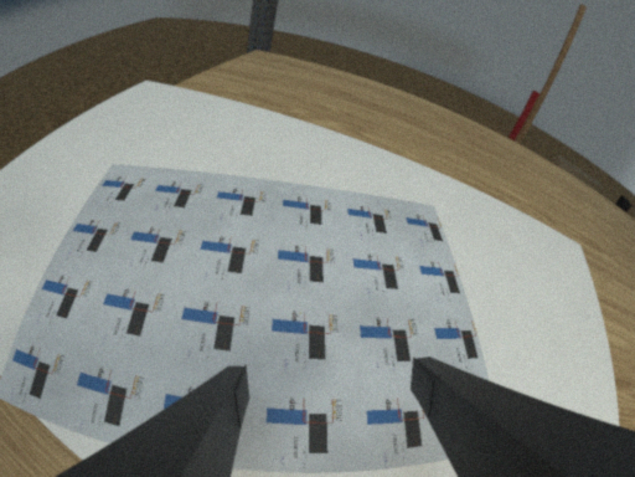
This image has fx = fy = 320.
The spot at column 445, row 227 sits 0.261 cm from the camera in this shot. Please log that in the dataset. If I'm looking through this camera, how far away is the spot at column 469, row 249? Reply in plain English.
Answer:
Estimated at 0.249 m.
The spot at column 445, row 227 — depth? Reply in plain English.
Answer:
That 0.261 cm doesn't fit this picture. I'd estimate 0.261 m.
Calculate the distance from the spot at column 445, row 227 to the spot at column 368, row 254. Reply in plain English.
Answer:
Looks like 0.088 m.
